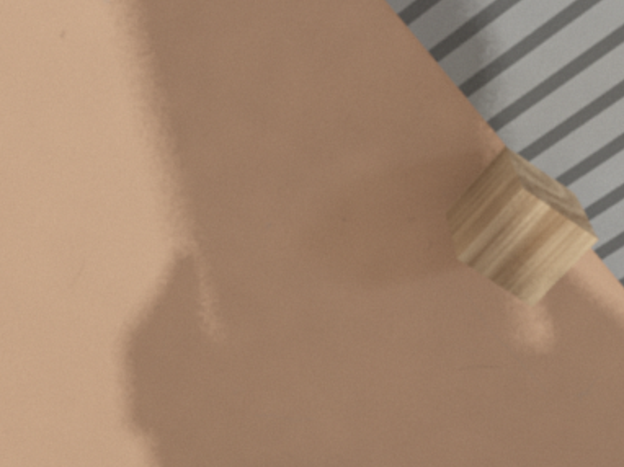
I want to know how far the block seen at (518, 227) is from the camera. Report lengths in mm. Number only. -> 320
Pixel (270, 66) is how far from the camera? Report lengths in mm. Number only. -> 326
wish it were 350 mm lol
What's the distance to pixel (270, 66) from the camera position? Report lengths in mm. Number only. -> 326
